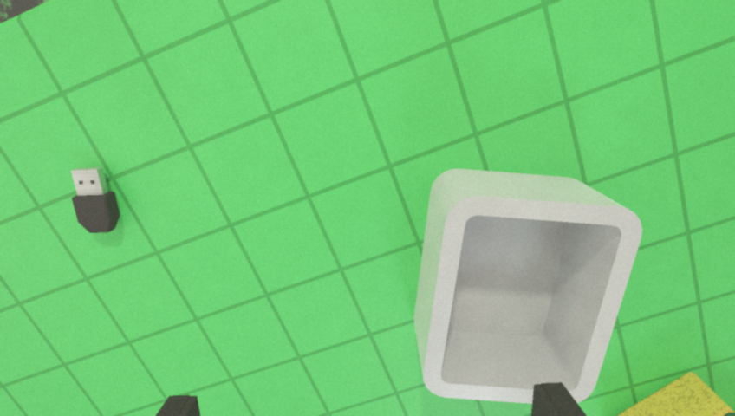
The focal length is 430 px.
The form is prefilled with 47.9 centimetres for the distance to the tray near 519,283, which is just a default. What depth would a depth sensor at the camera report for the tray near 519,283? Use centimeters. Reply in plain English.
The distance from the camera to the tray near 519,283 is 21.2 centimetres.
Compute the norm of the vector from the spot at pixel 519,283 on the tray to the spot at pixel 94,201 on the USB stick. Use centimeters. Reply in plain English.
The vector from the spot at pixel 519,283 on the tray to the spot at pixel 94,201 on the USB stick has a length of 20.3 centimetres.
